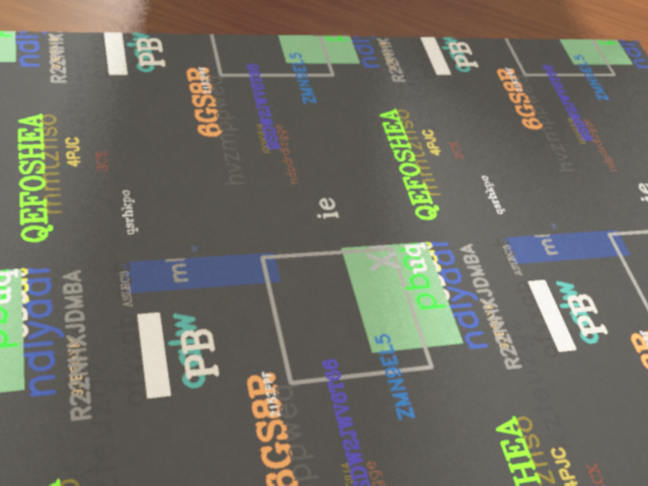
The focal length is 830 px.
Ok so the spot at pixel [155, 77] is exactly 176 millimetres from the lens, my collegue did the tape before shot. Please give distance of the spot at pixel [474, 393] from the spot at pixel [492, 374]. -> 6 millimetres
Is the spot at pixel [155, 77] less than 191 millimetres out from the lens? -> yes
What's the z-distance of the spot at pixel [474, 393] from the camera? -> 145 millimetres
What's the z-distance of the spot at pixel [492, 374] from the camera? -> 148 millimetres
